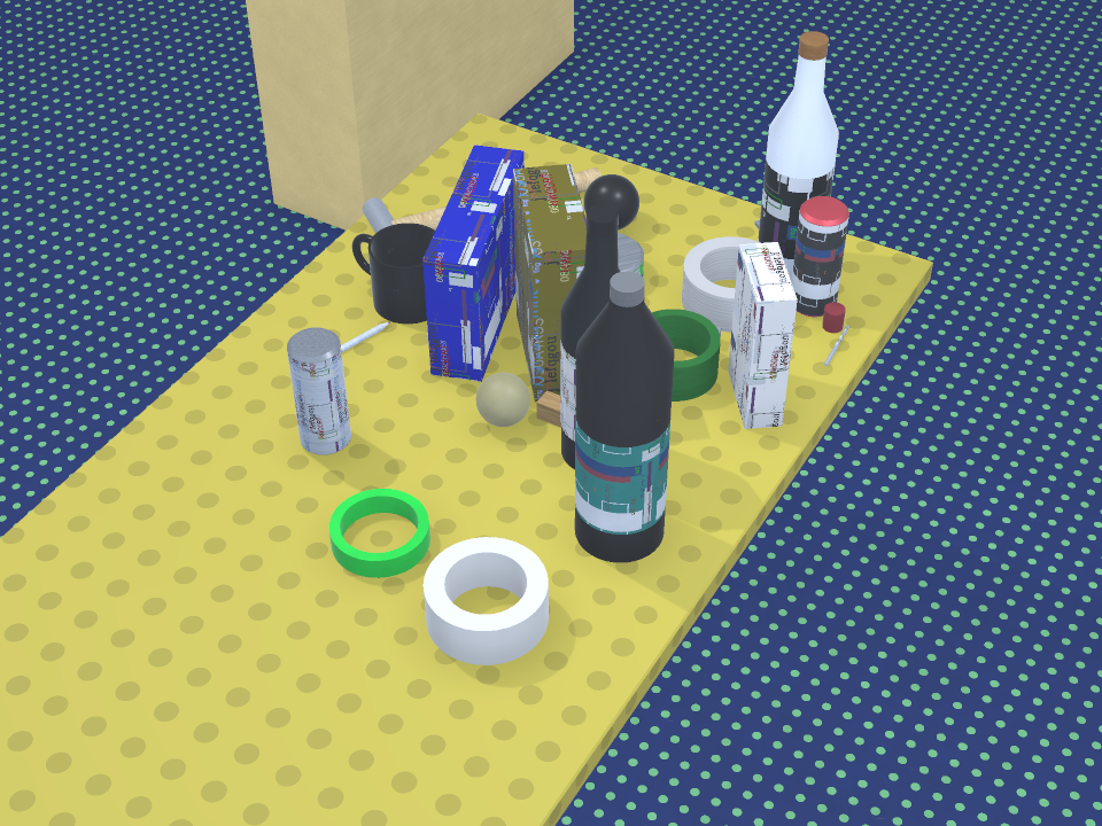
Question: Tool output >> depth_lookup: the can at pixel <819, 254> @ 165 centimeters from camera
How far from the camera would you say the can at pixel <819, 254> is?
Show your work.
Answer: Depth = 165.0 cm (your figure)
Answer: 165.0 cm
